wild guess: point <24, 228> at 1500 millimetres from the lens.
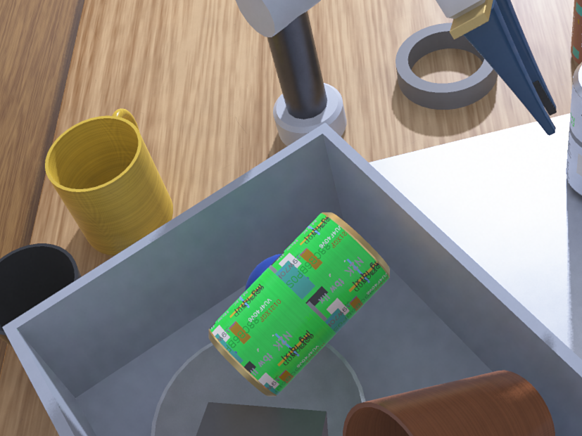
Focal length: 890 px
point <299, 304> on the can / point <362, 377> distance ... 151 millimetres
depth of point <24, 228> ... 1130 millimetres
